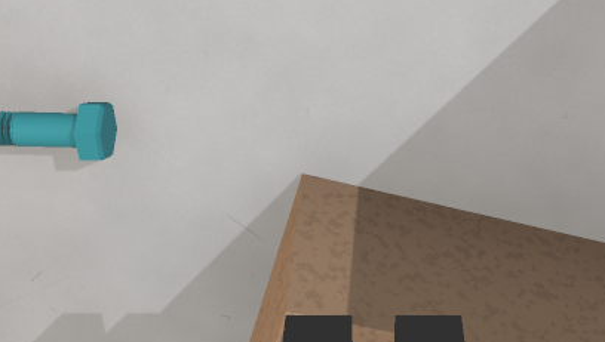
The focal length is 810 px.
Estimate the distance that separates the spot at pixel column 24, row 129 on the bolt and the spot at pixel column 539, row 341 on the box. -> 15.1 centimeters
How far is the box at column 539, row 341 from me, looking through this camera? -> 21.4 centimeters
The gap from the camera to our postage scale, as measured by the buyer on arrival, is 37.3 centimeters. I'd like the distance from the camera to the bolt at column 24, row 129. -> 22.8 centimeters
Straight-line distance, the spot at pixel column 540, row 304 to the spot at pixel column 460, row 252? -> 2.7 centimeters
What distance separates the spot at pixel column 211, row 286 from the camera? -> 27.9 centimeters
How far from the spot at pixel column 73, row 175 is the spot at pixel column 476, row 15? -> 13 centimeters
